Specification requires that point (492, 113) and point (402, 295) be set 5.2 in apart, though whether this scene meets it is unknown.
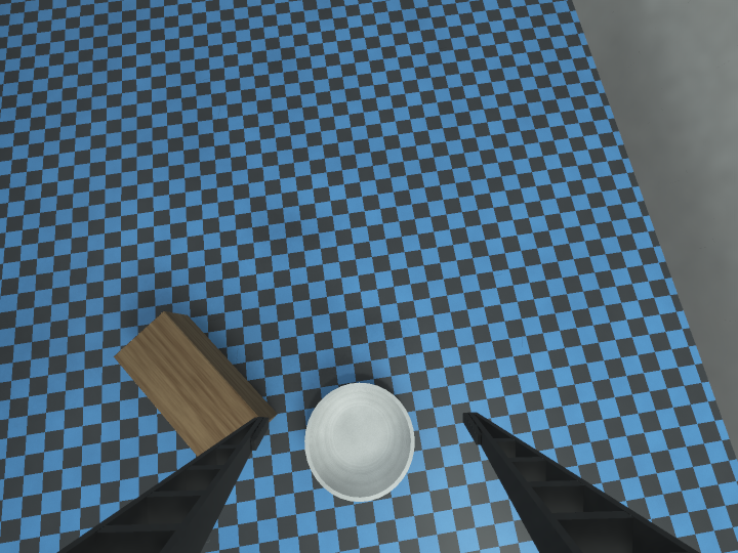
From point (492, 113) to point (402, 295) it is 8.6 in.
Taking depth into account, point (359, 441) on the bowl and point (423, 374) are 3.1 in apart.
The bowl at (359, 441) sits 10.8 in from the camera.
